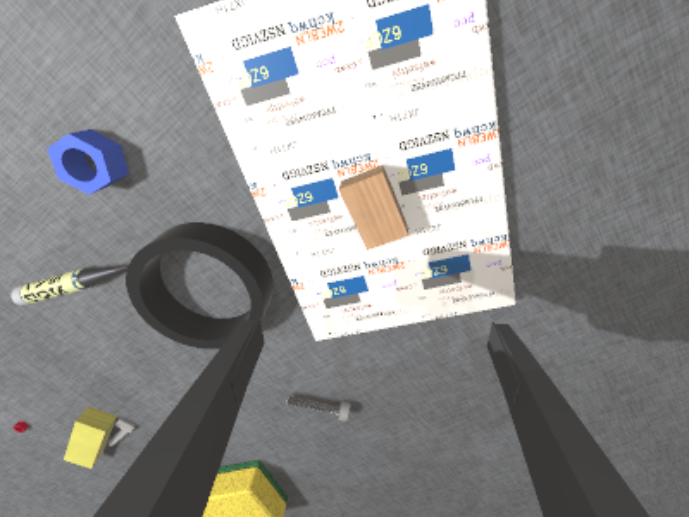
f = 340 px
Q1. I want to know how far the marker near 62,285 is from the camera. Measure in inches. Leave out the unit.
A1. 10.4

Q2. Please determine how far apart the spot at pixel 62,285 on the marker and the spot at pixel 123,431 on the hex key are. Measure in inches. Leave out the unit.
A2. 7

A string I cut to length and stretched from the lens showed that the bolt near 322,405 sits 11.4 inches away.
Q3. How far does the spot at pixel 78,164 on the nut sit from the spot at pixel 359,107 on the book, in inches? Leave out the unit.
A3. 6.5

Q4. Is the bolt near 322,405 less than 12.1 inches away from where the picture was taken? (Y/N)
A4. Y

